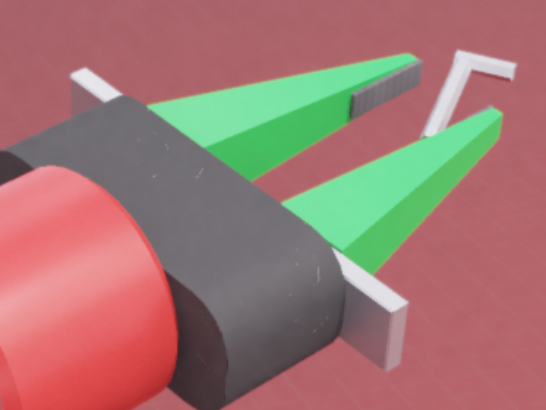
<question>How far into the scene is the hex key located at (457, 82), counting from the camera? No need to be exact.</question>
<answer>24 inches.</answer>
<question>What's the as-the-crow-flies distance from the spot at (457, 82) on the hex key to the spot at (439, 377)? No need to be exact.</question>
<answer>27 inches.</answer>
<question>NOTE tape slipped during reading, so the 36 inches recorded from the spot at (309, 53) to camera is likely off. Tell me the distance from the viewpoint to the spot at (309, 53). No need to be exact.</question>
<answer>82 inches.</answer>
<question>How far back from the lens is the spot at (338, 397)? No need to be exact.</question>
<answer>50 inches.</answer>
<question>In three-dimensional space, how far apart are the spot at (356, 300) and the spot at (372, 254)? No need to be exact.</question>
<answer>1 inch.</answer>
